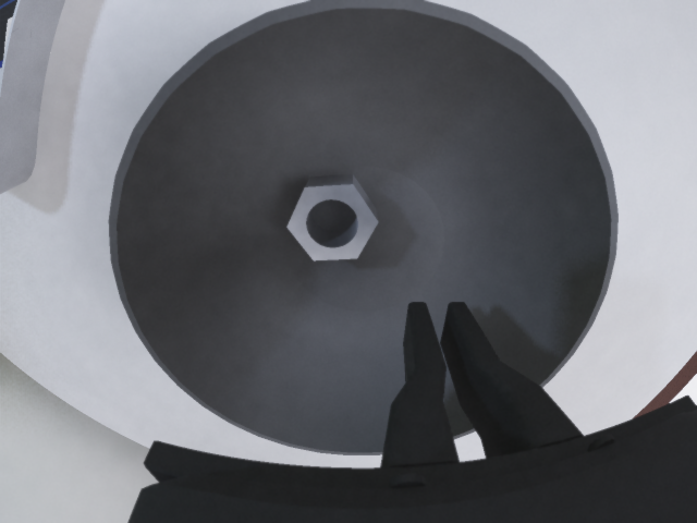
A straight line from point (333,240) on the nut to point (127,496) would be 0.343 m long.
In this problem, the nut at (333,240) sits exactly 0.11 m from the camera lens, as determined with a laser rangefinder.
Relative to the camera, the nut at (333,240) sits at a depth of 0.11 m.
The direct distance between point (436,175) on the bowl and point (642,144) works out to 0.11 m.
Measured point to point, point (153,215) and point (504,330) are 0.13 m apart.
